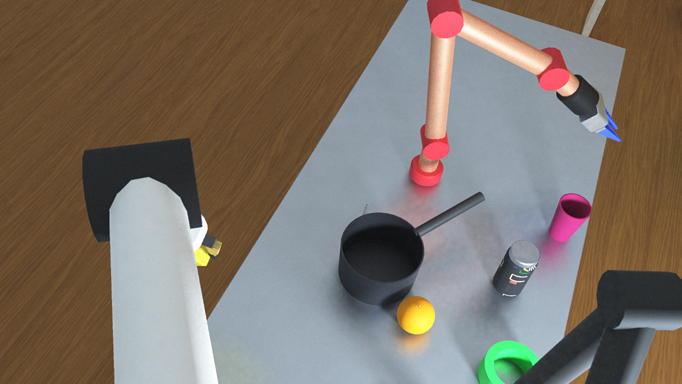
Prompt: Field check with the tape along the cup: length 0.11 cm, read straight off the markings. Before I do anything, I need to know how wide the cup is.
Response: about 0.07 metres

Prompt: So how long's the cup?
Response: 0.11 cm can't be right. It looks like about 0.11 metres.

